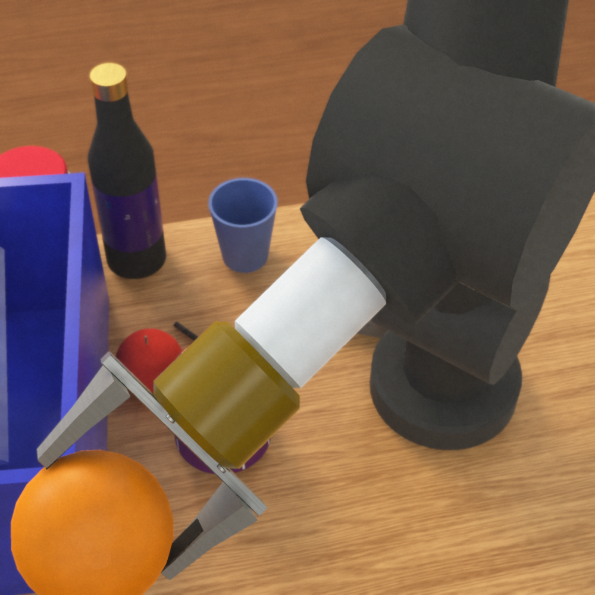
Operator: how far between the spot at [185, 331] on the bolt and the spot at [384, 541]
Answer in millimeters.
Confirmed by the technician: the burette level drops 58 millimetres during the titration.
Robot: about 277 millimetres
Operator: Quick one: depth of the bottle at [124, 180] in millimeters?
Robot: about 994 millimetres
